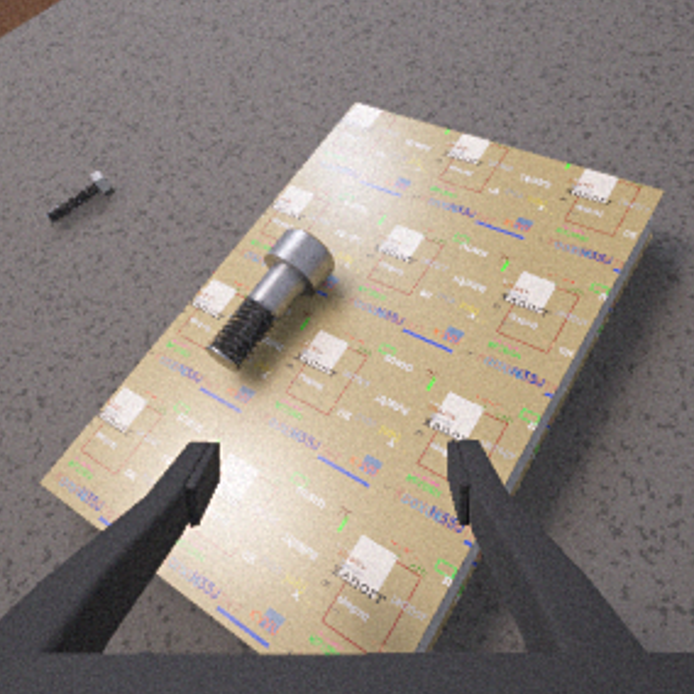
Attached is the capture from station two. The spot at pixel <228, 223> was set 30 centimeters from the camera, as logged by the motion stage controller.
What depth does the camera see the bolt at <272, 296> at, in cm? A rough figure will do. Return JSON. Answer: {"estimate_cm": 22}
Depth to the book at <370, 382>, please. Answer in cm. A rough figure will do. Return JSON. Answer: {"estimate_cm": 22}
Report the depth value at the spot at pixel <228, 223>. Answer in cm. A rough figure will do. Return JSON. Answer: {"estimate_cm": 30}
